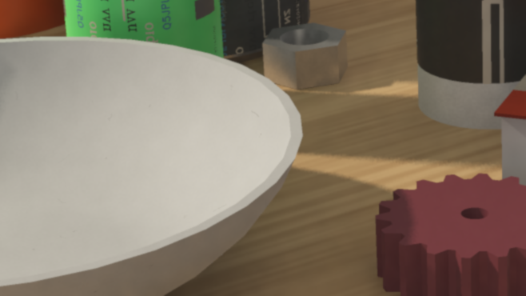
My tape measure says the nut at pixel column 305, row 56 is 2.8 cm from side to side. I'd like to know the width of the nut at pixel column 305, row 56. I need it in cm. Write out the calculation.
Real size = 2.8 cm (as stated)
No estimate is needed, so the answer is 2.8 cm.
